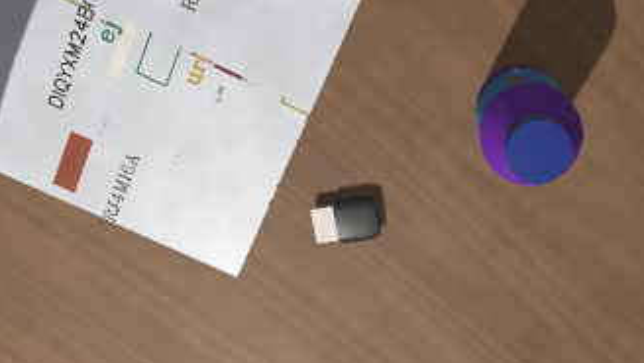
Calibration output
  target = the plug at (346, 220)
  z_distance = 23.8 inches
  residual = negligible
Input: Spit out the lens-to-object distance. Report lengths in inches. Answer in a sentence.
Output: That's 23.8 inches.
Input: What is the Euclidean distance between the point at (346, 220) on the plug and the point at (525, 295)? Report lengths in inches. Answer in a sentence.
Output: I get 6.4 inches.
